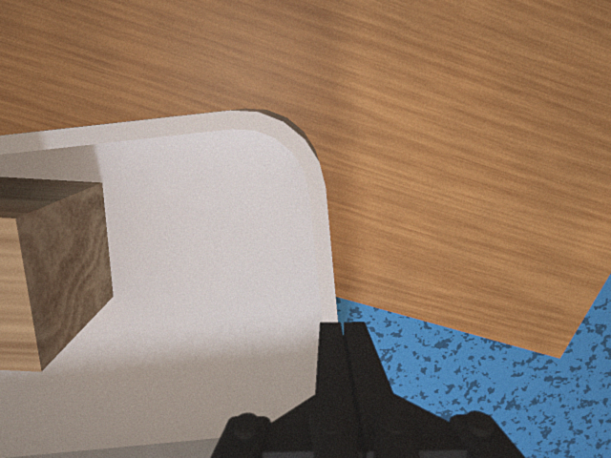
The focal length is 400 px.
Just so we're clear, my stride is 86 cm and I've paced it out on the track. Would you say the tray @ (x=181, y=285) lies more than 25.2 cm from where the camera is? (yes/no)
no
